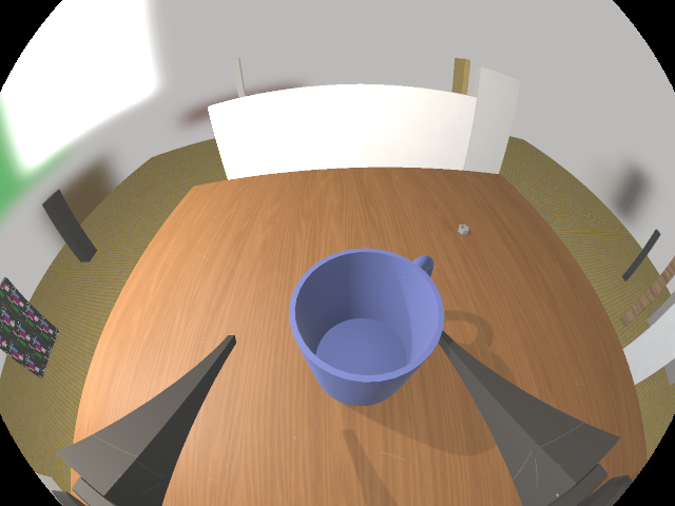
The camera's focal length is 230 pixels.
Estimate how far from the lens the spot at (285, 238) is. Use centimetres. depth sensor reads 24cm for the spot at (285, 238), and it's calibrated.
24cm
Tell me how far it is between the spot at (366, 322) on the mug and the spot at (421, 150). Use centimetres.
46.2cm
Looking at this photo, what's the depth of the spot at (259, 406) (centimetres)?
12.5cm
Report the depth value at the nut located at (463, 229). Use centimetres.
23.8cm
